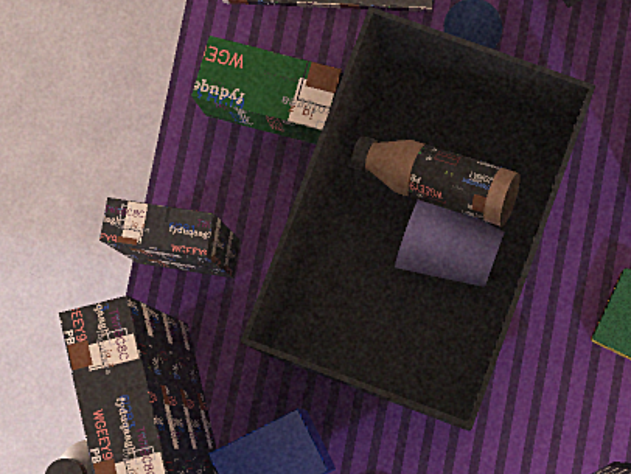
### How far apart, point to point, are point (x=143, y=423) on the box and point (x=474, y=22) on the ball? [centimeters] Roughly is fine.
The 3D distance between point (x=143, y=423) on the box and point (x=474, y=22) on the ball comes to 50 cm.

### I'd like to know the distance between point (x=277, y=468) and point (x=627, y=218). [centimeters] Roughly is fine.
The direct distance between point (x=277, y=468) and point (x=627, y=218) works out to 40 cm.

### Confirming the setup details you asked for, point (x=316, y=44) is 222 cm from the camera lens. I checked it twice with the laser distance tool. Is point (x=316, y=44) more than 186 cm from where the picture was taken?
Yes.

